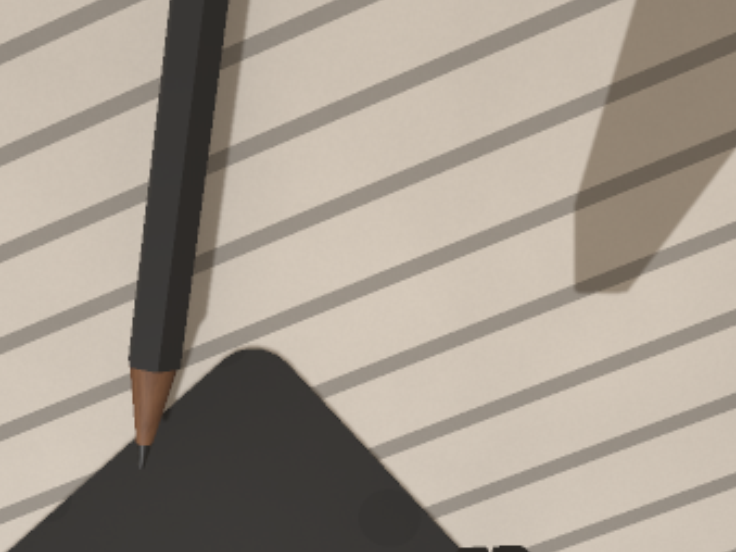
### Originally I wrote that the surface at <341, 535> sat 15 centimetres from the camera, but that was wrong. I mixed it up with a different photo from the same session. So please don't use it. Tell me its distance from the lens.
12 centimetres

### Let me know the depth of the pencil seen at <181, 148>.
11 centimetres

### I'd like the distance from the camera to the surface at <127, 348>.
12 centimetres

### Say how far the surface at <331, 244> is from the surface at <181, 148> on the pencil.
3 centimetres

